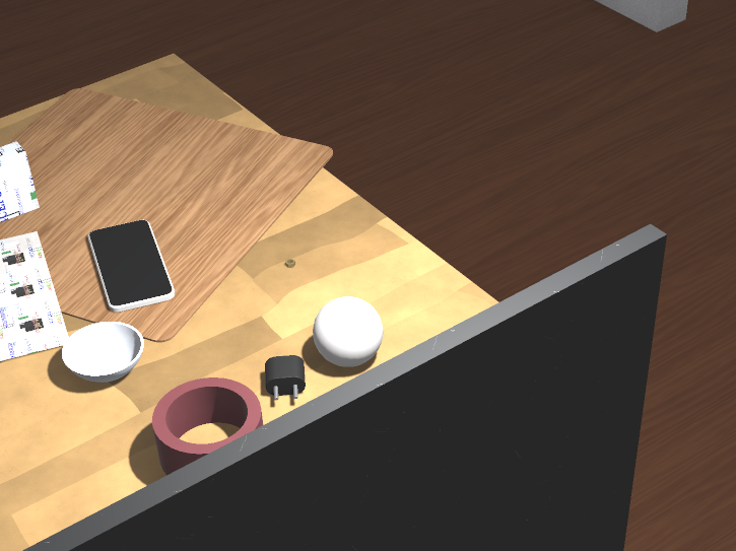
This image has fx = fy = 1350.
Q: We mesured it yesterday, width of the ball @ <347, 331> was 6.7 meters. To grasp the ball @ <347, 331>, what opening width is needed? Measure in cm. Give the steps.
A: 6.7 meters can't be right, so I'll go by the picture.
Distance from the camera ≈ 132.0 cm
Endpoints: (313, 331), (382, 331)
Size in the image = 382 - 313 = 69 px
True size = distance from the camera · size in the image / focal length = 132.0 · 69 / 1350 = 6.7 cm
